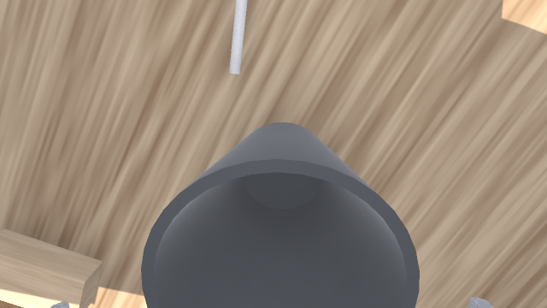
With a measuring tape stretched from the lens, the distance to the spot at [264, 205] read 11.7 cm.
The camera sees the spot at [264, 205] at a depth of 11.7 cm.
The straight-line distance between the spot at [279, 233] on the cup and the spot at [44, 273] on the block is 8.9 cm.
